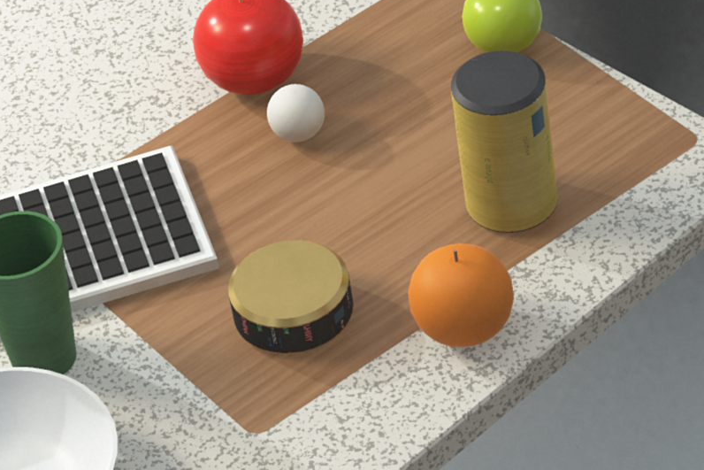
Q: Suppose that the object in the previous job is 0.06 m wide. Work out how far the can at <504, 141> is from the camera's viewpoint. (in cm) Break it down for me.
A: Physical size ≈ 6.6 cm
Edge pixels: (458, 147), (551, 136)
Size in pixels = √((551 − 458)² + (147 − 136)²) = 94 px
Focal length ≈ 3180 px
Distance from the camera = focal length × physical size ÷ size in pixels = 3180 × 6.6 ÷ 94 = 223.3 cm
